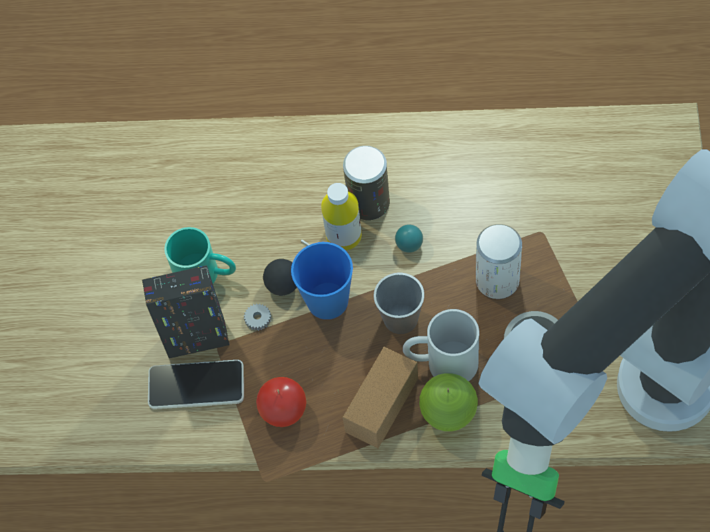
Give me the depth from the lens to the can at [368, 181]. 2.23 m.
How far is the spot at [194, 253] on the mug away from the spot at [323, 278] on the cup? 0.21 m.
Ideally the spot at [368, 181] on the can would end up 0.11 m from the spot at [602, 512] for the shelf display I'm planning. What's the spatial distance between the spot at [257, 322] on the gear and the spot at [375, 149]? 0.32 m.
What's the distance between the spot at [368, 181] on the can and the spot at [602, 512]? 0.94 m.
